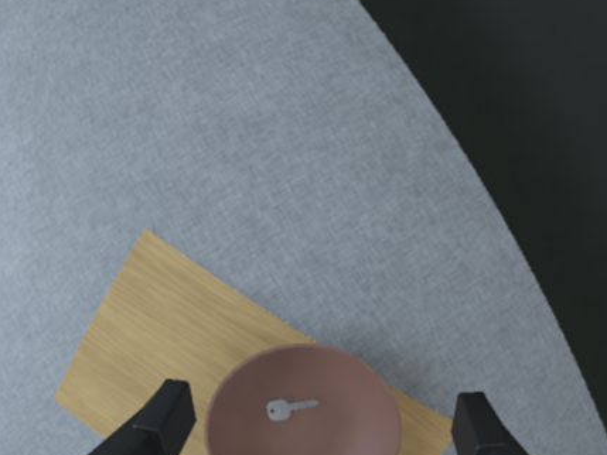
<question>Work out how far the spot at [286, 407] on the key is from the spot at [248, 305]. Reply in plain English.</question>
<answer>Around 0.103 metres, point to point.</answer>
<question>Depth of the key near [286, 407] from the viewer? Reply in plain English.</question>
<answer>0.373 metres or so.</answer>
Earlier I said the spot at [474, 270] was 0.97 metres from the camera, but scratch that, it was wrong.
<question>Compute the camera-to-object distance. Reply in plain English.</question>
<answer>0.403 metres or so.</answer>
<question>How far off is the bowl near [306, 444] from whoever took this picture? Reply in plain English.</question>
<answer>Somewhere near 0.374 metres.</answer>
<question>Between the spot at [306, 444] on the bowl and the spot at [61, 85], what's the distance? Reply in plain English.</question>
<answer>About 0.458 metres.</answer>
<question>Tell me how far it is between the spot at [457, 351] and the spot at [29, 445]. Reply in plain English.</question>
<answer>Somewhere around 0.486 metres.</answer>
